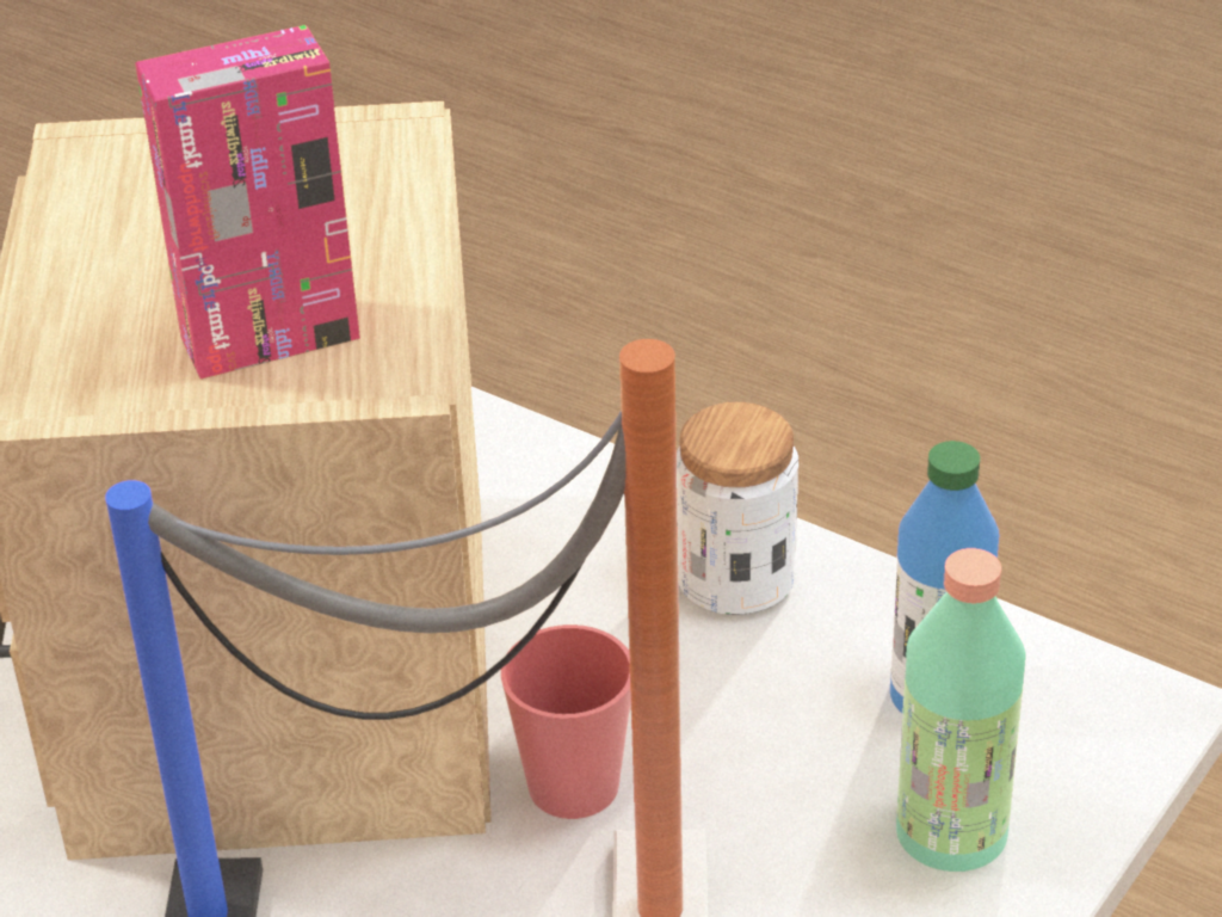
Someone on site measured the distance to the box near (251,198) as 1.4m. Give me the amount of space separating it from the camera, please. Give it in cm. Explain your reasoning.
Distance = 140.0 cm (given)
Answer: 140.0 cm
